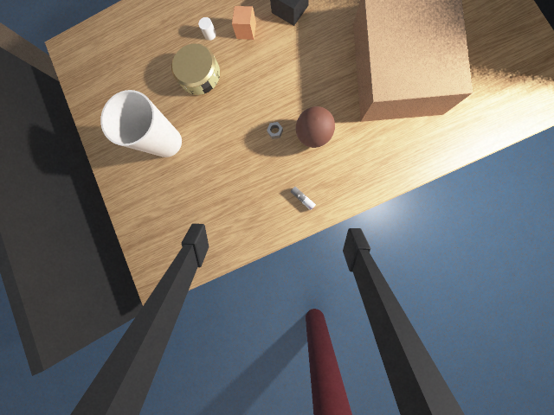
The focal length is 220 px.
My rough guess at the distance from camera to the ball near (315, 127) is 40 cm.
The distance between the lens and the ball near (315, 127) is 35 cm.
